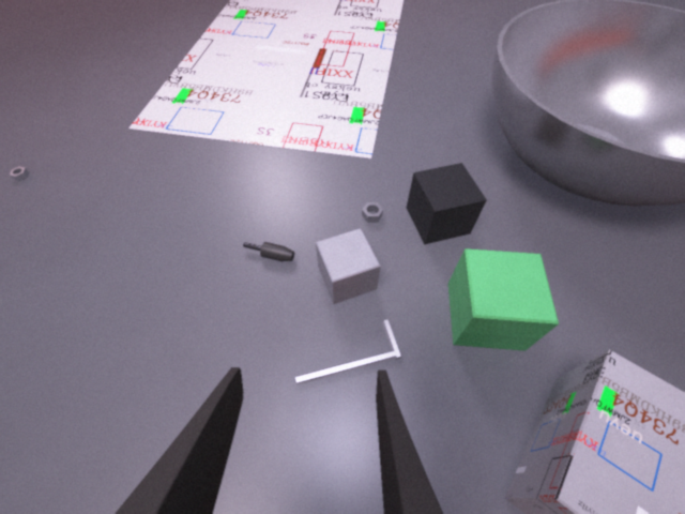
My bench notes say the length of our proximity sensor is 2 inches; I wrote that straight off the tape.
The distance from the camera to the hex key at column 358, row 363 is 7.7 inches.
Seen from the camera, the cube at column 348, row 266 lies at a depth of 7.9 inches.
